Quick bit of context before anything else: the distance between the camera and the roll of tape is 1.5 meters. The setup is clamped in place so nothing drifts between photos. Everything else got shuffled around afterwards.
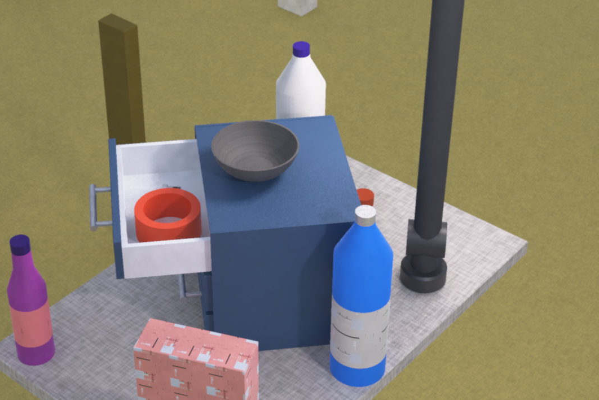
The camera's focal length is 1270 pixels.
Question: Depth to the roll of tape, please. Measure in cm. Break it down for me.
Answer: Depth = 150.0 cm, as given
Answer: 150.0 cm
